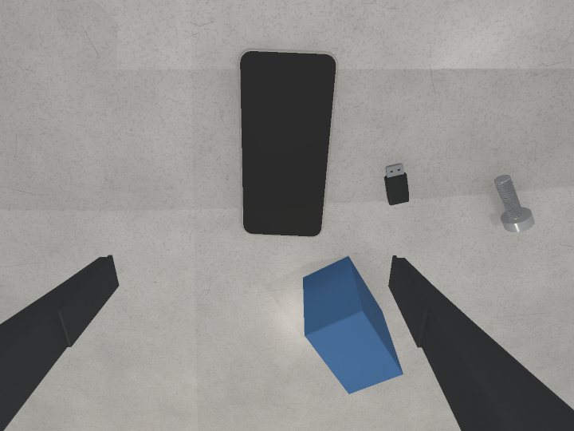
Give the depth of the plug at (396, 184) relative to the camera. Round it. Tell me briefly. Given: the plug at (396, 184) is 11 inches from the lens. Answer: 11 inches.
